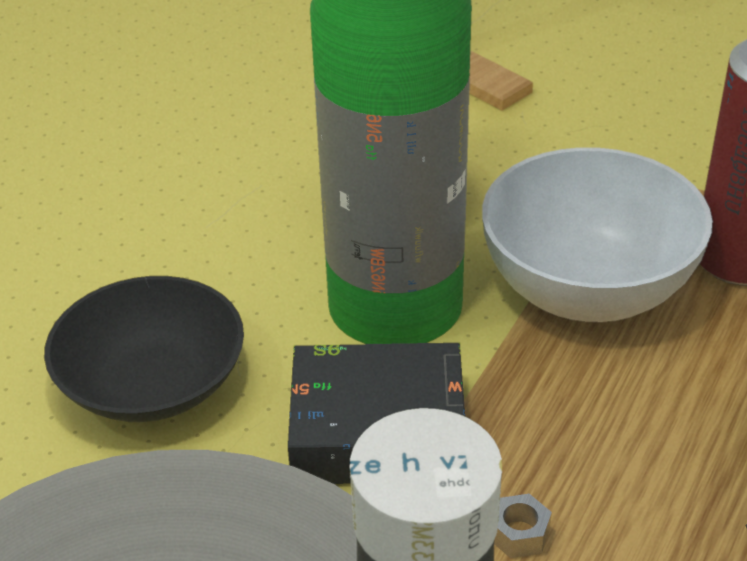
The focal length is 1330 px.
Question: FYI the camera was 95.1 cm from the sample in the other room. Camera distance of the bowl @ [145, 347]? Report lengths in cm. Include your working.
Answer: Physical size ≈ 10.2 cm
Endpoints: (44, 349), (241, 349)
Size in pixels = 241 - 44 = 197 px
Distance = focal length * physical size / size in pixels = 1330 * 10.2 / 197 = 68.9 cm
